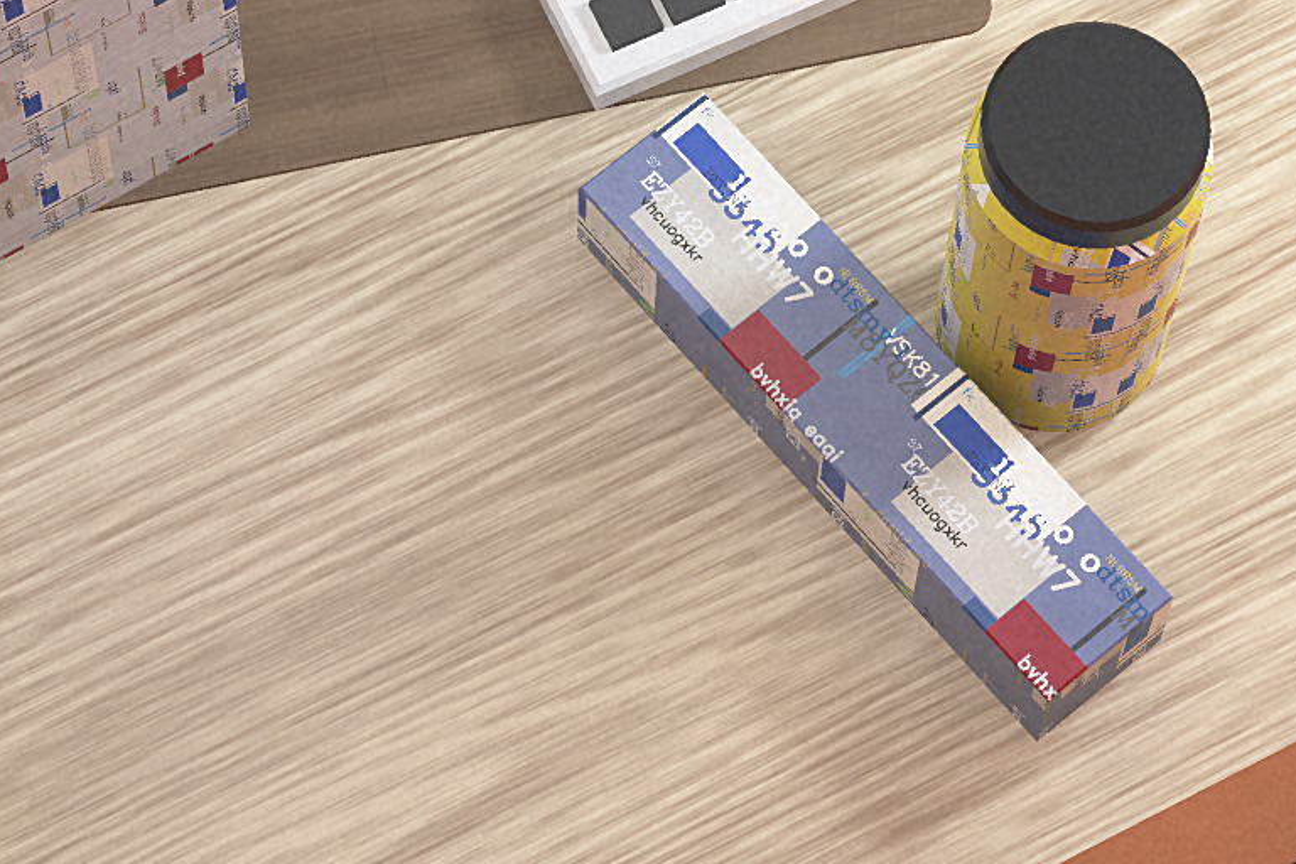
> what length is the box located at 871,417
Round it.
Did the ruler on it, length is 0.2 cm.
0.2 cm can't be right. It looks like about 0.2 meters.
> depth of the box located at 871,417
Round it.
Approximately 1.5 meters.
